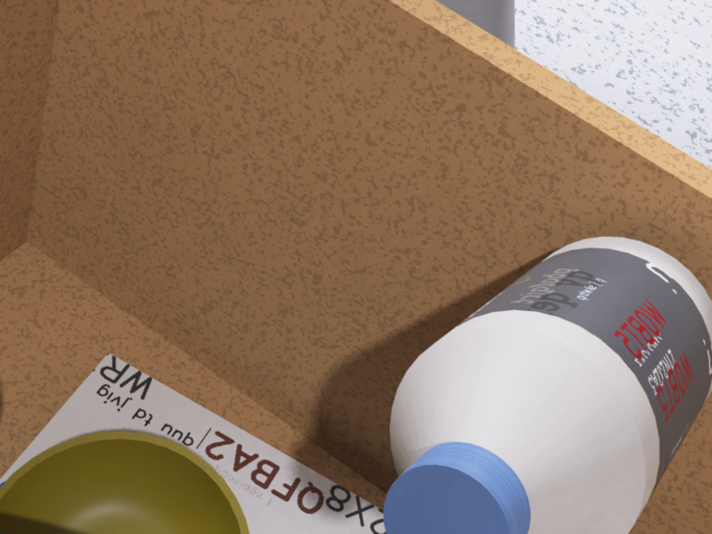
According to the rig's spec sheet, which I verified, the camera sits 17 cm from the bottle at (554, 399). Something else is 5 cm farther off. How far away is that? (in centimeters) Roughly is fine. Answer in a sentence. Going by the figure you gave, it's 22 cm.
